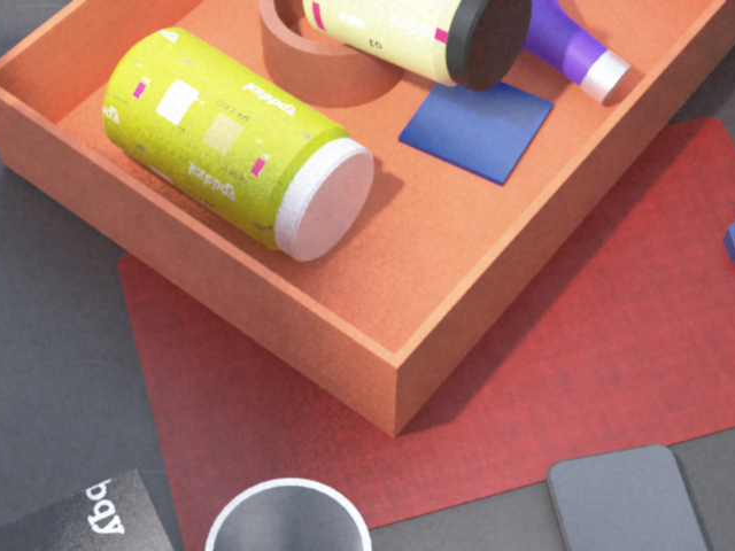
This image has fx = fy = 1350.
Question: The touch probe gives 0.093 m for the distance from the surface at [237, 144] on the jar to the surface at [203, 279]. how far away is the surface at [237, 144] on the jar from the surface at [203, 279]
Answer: 0.093 m

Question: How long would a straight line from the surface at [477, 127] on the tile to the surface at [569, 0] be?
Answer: about 0.161 m

